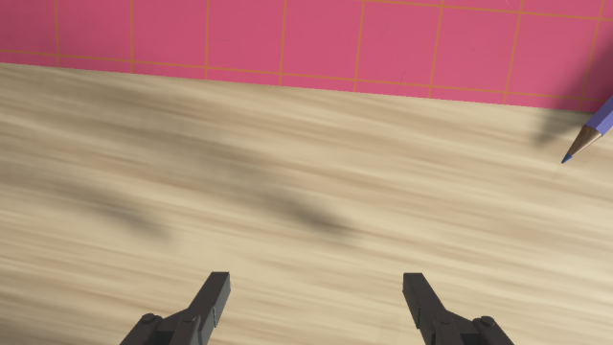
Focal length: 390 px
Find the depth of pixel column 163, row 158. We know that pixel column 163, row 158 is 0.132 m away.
0.132 m
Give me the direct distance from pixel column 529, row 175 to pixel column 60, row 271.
~0.169 m
